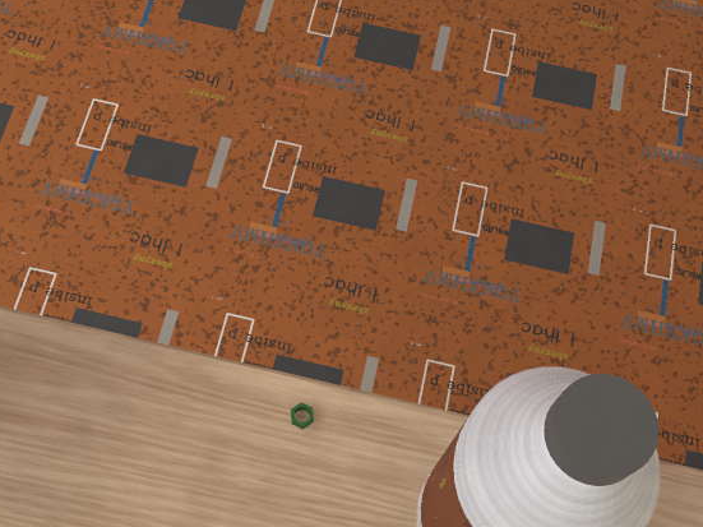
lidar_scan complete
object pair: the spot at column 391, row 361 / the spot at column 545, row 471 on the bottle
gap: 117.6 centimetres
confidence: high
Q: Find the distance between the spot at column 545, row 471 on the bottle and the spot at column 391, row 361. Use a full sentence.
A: A string stretched from the spot at column 545, row 471 on the bottle to the spot at column 391, row 361 would measure 117.6 centimetres.
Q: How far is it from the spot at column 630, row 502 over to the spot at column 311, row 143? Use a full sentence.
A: In the real scene, the spot at column 630, row 502 and the spot at column 311, row 143 are separated by 134.3 centimetres, point to point.
